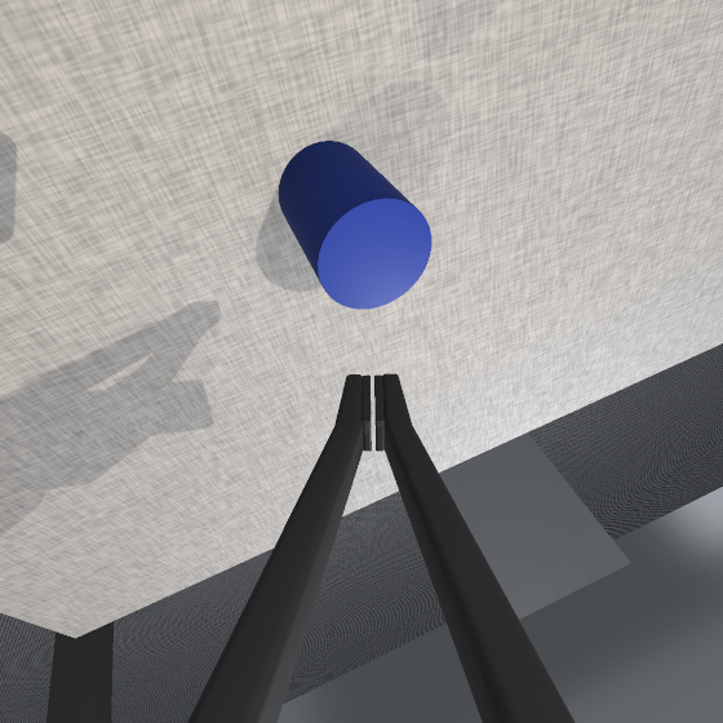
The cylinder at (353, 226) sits 16.3 cm from the camera.
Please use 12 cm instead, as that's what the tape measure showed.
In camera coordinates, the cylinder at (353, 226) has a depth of 12 cm.
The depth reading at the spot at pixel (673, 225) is 24.2 cm.
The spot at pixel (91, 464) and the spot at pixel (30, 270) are 10 cm apart.
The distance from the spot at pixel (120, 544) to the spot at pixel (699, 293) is 38.6 cm.
